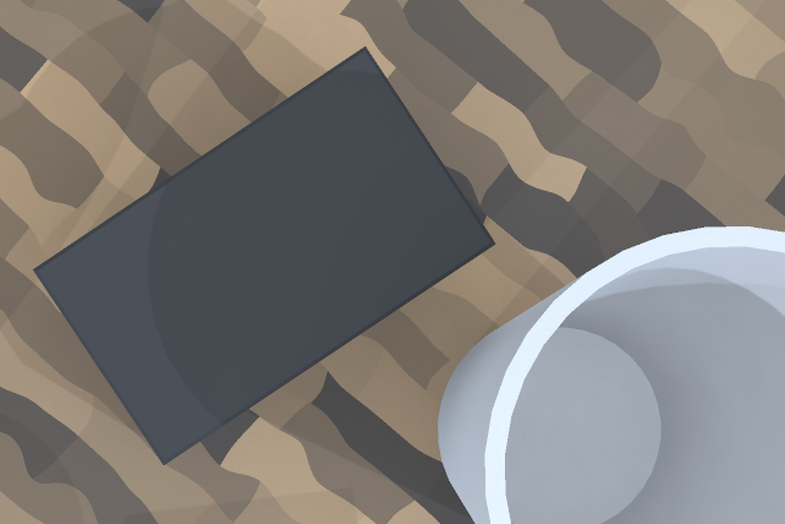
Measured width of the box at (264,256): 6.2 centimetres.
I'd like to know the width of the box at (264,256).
6.2 centimetres

